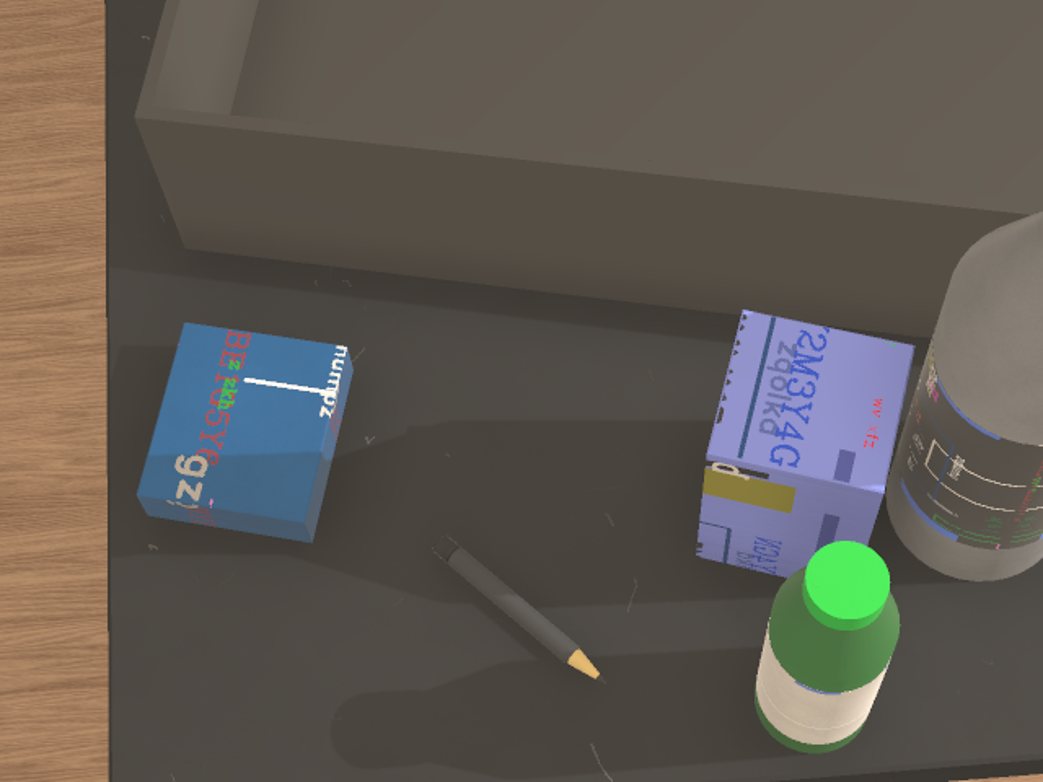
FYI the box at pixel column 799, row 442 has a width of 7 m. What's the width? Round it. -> Roughly 7 centimeters. The 7 m figure must have the wrong number or unit.
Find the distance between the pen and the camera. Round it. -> 91 centimeters
